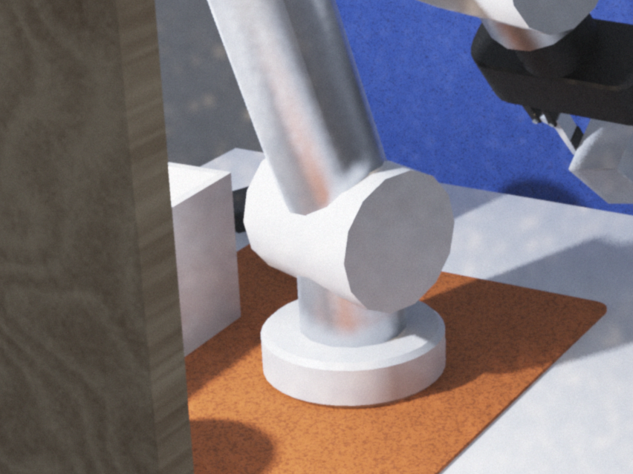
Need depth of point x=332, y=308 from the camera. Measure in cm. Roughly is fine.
121 cm
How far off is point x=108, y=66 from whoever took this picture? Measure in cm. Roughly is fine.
58 cm
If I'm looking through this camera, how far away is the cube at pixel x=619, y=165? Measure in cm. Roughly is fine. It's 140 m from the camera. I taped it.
I think there's been a mix-up: it looks like 136 cm, not 140 m.
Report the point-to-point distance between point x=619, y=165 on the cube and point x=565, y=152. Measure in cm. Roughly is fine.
34 cm
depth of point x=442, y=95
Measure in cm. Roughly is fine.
175 cm
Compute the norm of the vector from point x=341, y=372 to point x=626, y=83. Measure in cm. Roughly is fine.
29 cm
